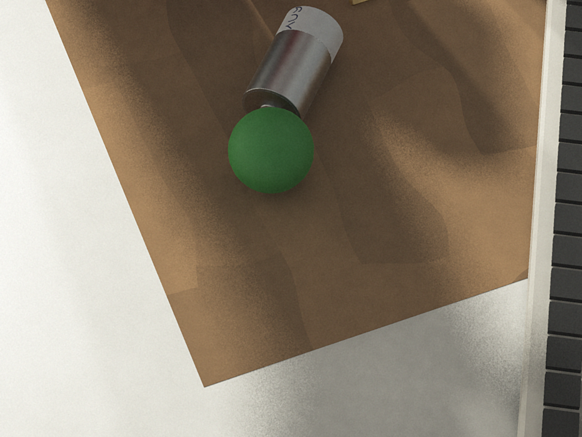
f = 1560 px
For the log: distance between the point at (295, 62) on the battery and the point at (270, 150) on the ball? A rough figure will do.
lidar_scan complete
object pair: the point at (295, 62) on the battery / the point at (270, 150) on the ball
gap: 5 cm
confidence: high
5 cm
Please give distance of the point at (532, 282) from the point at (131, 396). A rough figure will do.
16 cm
